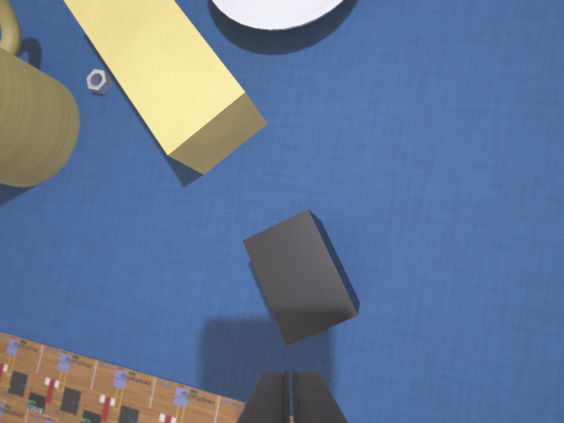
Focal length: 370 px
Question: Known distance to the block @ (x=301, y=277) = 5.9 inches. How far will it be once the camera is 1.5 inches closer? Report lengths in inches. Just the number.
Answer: 4.4

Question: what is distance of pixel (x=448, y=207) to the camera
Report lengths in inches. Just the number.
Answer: 7.3

